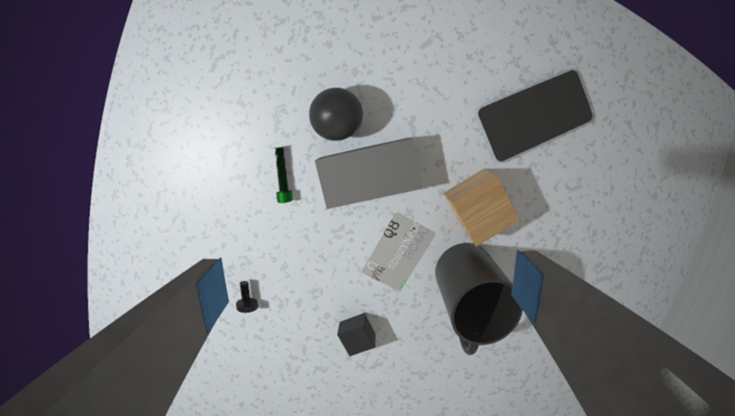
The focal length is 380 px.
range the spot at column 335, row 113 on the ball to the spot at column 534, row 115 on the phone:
23 cm.
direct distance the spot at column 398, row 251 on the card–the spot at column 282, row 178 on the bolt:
16 cm.
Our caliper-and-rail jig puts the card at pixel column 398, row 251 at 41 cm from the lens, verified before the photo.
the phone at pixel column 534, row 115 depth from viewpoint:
37 cm.
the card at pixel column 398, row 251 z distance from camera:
41 cm.
